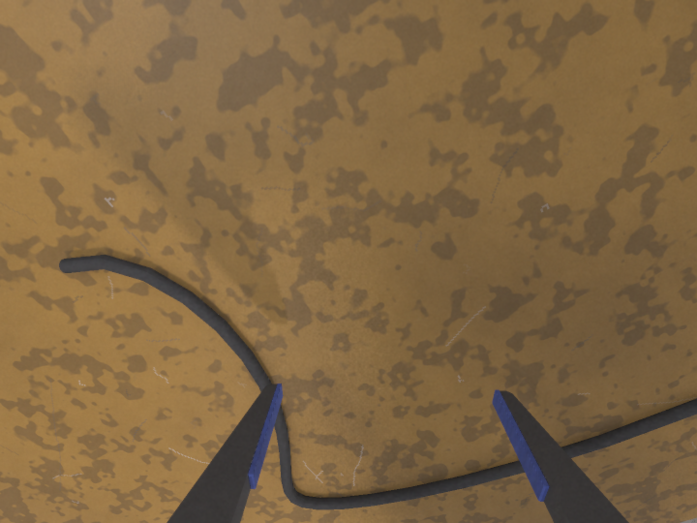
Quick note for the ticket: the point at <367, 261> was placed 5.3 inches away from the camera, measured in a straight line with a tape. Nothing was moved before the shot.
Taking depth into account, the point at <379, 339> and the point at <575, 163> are 4.2 inches apart.
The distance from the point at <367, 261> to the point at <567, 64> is 3.9 inches.
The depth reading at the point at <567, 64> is 4.2 inches.
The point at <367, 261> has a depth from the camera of 5.3 inches.
